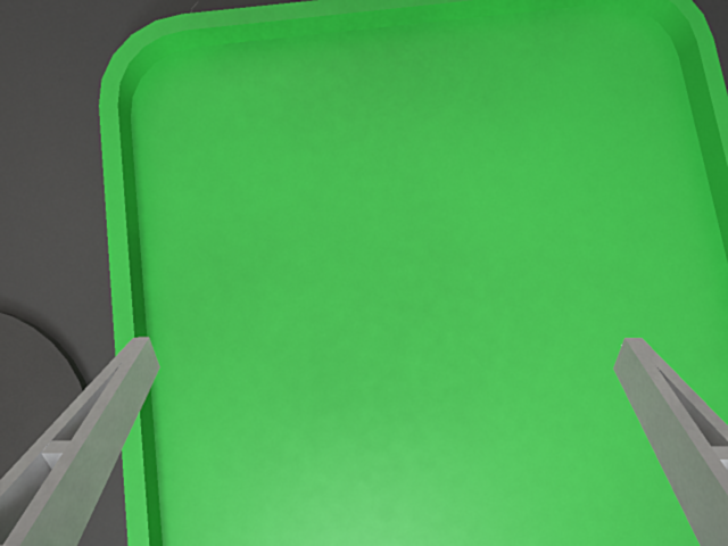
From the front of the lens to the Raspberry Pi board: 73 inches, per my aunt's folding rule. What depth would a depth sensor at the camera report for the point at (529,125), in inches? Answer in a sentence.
The camera sees the point at (529,125) at a depth of 7.4 inches.
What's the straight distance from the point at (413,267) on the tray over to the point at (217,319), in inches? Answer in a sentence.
In the real scene, the point at (413,267) on the tray and the point at (217,319) are separated by 2.8 inches, point to point.
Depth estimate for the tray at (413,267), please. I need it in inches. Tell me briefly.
The depth of the tray at (413,267) is 7 inches.
